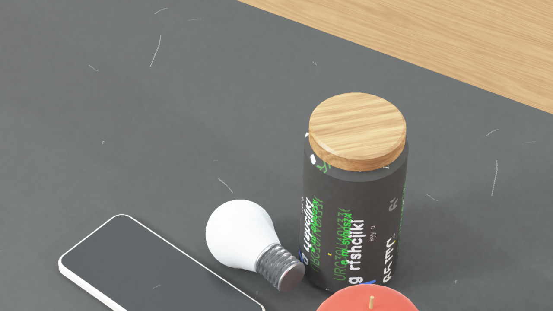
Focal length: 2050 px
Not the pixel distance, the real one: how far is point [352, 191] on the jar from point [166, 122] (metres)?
approx 0.25 m

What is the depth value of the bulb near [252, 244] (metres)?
Close to 1.43 m.

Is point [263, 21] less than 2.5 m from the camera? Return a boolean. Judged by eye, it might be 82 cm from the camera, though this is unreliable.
True

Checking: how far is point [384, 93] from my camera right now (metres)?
It's about 1.61 m away.

